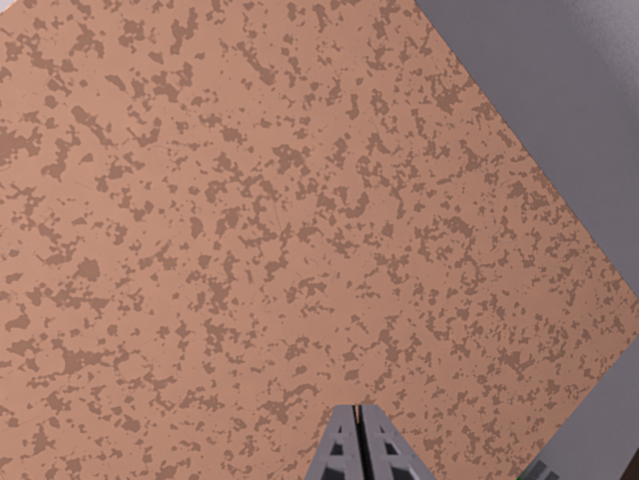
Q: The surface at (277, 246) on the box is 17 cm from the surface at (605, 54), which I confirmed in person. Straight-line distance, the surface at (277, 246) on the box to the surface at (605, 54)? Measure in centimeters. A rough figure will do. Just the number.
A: 17
